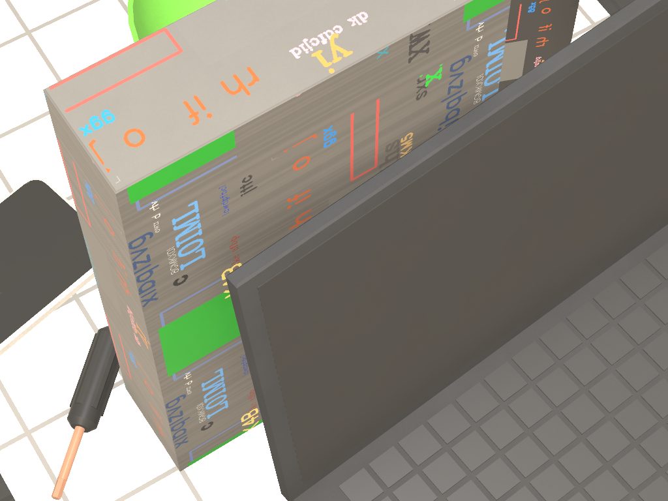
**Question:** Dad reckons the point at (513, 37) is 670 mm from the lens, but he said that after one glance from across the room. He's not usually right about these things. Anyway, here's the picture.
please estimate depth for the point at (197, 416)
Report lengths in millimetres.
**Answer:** Measured from the camera, the point at (197, 416) is 800 mm away.

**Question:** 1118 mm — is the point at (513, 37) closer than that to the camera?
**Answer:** yep

